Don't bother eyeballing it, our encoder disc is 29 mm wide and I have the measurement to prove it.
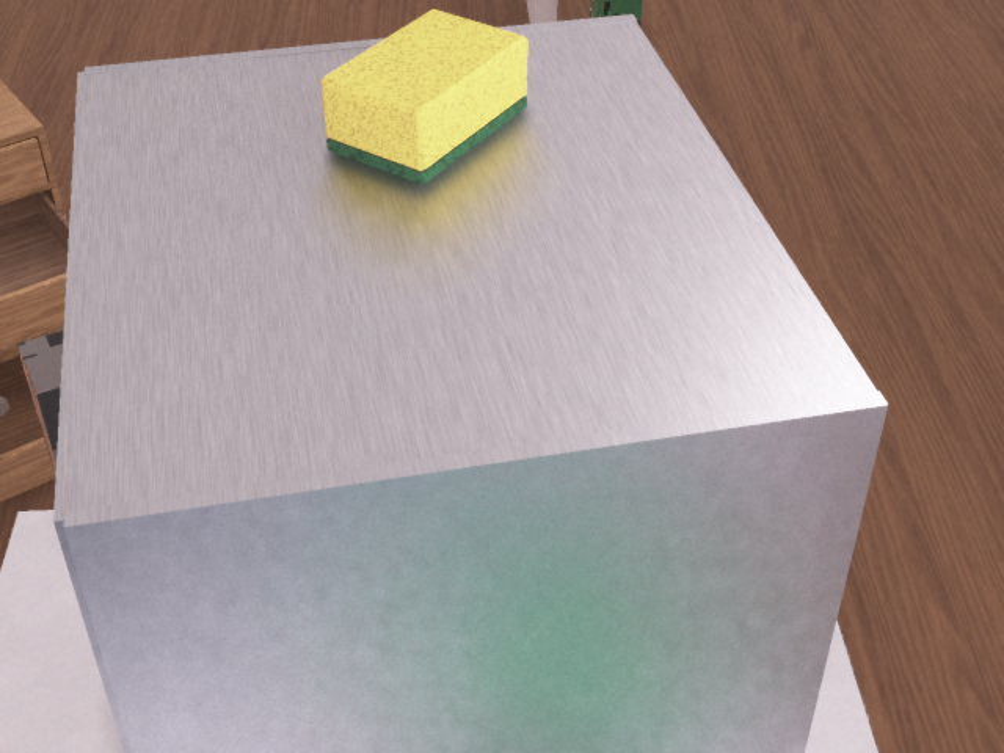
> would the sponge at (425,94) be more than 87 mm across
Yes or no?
No
